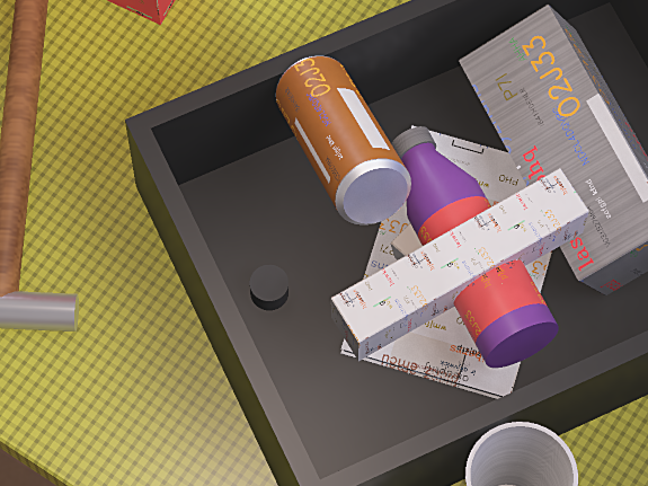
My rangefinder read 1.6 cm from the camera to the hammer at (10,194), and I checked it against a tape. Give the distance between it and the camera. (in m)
1.6 cm can't be right. It looks like about 1.65 metres.

